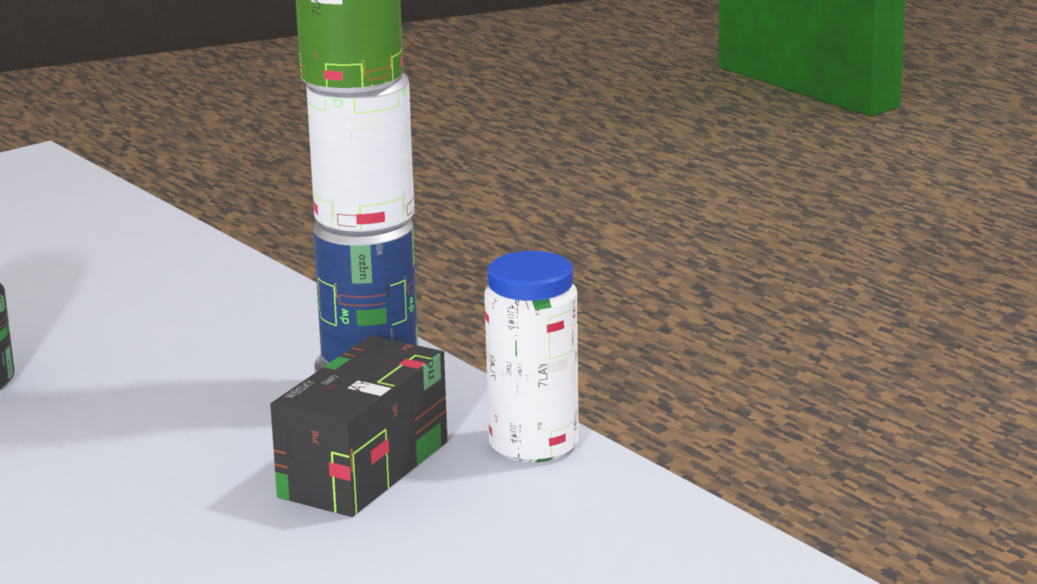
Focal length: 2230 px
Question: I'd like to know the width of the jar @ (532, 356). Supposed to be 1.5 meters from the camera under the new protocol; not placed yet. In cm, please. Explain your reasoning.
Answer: Distance ≈ 158.6 cm
Endpoints: (487, 357), (577, 355)
Apparent size = √((577 - 487)² + (357 - 355)²) = 90 px
True size = distance × apparent size / focal length = 158.6 × 90 / 2230 = 6.4 cm
